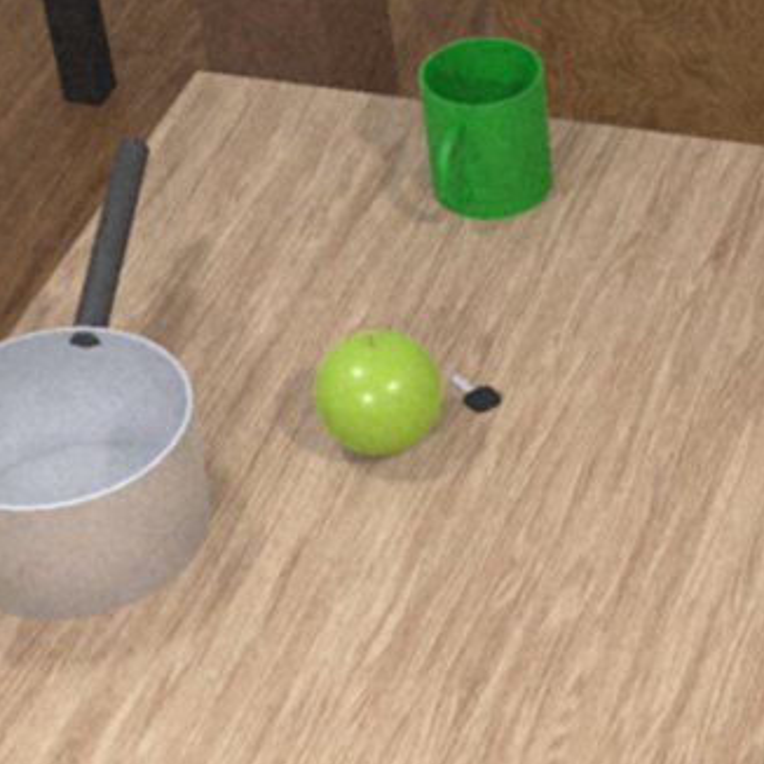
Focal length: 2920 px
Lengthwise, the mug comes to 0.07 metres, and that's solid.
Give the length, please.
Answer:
I'll go with the given 0.07 metres.
